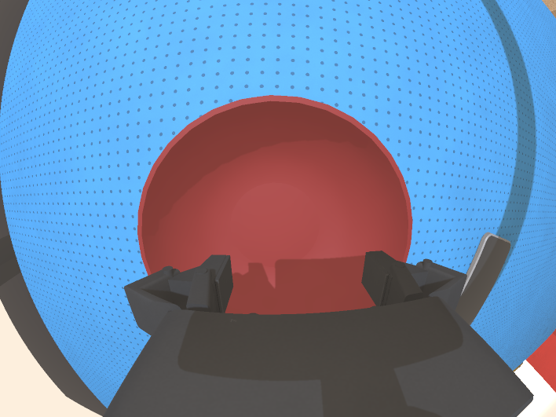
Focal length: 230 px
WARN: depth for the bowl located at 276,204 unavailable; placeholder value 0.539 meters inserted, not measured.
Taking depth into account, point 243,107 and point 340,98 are 0.08 meters apart.
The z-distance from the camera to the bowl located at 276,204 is 0.155 meters.
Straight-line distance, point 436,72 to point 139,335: 0.394 meters.
